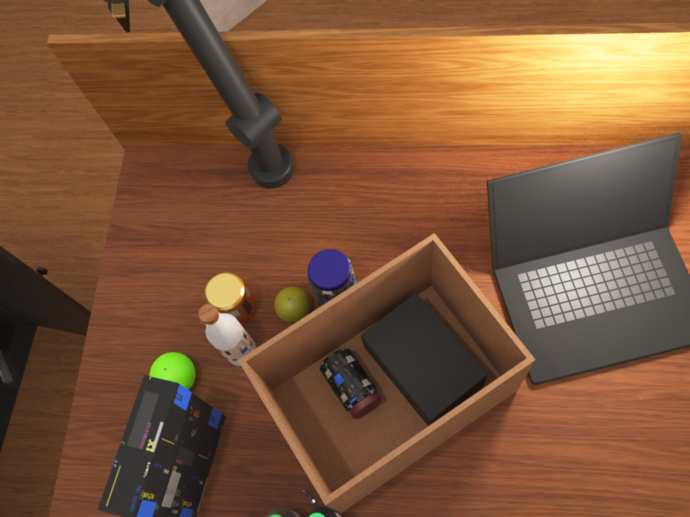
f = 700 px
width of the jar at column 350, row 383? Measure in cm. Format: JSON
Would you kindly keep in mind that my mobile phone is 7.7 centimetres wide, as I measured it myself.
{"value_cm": 6.4}

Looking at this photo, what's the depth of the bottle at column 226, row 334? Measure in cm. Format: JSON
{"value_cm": 119.5}

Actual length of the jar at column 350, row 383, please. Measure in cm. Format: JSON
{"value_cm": 12}

